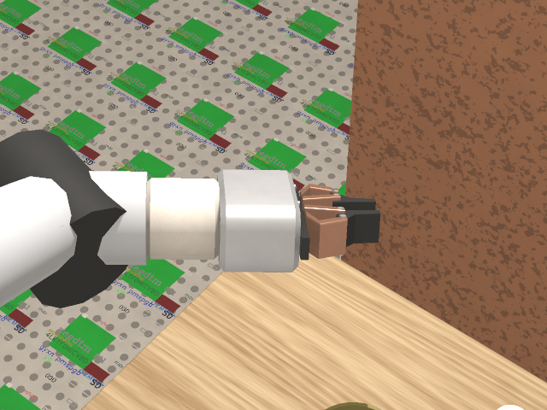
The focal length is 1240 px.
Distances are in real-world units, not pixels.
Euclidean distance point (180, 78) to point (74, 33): 30 cm.
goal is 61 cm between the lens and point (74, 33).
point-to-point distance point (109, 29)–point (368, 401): 193 cm.
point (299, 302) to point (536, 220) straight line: 25 cm.
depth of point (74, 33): 288 cm.
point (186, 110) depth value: 271 cm.
